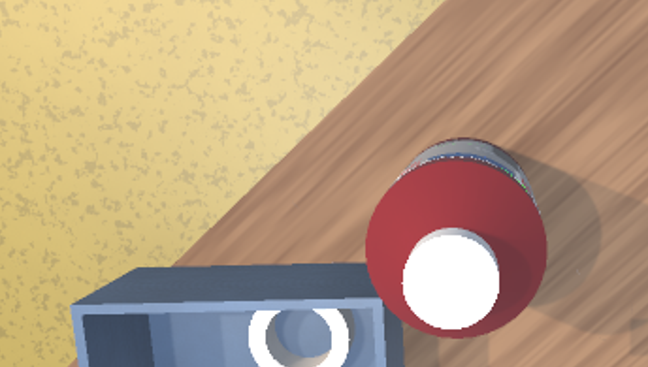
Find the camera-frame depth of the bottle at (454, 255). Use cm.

The bottle at (454, 255) has a depth from the camera of 25.5 cm.

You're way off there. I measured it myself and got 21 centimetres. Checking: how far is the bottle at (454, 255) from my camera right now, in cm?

The bottle at (454, 255) has a depth from the camera of 21 cm.

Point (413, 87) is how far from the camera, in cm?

Along the camera's viewing axis, point (413, 87) is 32.8 cm out.

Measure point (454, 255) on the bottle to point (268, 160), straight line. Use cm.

In the real scene, point (454, 255) on the bottle and point (268, 160) are separated by 14.5 cm, point to point.

